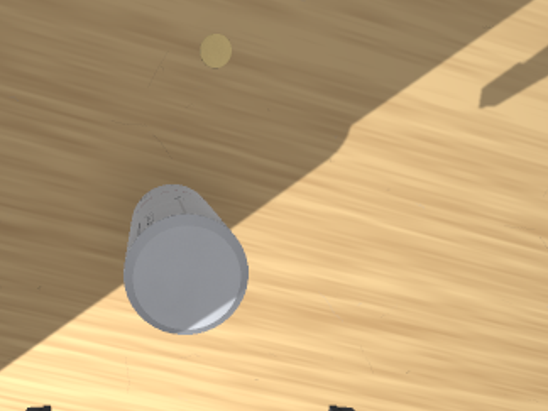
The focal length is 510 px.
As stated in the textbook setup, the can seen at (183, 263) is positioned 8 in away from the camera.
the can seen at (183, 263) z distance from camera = 8 in
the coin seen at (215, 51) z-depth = 13 in
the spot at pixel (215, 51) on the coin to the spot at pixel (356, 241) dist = 6 in
